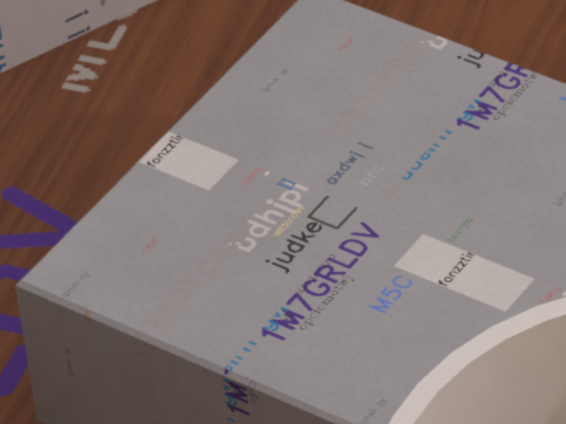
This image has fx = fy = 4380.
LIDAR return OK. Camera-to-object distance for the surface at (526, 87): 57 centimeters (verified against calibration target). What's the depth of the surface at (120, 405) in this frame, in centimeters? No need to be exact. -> 55
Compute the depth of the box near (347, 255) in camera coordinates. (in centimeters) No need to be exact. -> 55
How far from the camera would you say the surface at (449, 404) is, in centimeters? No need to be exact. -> 46
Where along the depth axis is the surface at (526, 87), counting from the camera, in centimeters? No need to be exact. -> 57
